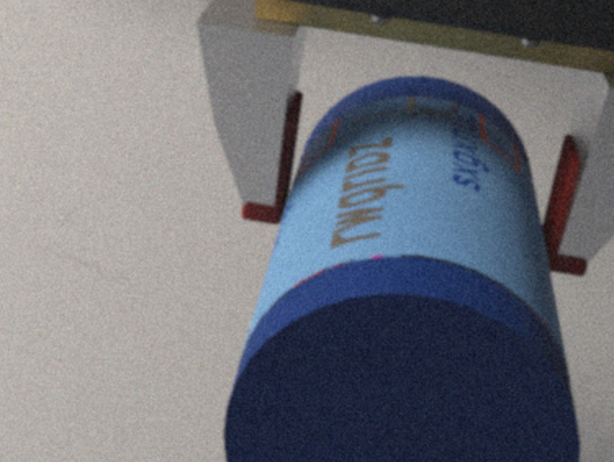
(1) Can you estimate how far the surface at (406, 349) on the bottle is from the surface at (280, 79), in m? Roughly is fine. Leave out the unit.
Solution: 0.09
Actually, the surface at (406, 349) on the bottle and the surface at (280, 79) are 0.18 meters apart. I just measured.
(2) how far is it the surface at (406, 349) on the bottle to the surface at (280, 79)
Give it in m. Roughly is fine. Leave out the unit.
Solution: 0.18
